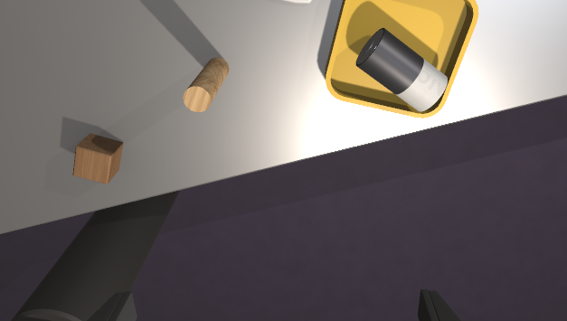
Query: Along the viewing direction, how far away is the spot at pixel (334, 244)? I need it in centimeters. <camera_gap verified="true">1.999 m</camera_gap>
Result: 199.9 cm.
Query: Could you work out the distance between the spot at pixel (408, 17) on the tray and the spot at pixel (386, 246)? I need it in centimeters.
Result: 168.6 cm.
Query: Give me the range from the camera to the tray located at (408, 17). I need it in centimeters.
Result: 43.1 cm.
